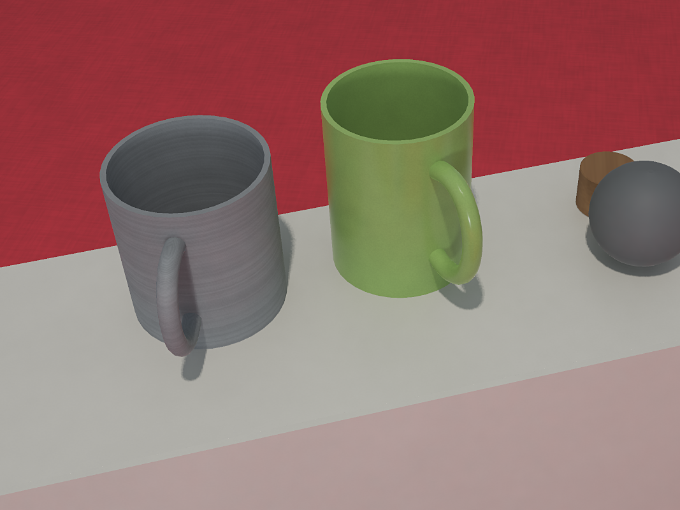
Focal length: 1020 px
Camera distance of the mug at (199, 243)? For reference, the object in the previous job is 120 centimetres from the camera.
Relative to the camera, the mug at (199, 243) sits at a depth of 47.9 centimetres.
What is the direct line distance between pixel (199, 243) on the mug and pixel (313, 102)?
In the real scene, pixel (199, 243) on the mug and pixel (313, 102) are separated by 98.7 centimetres, point to point.
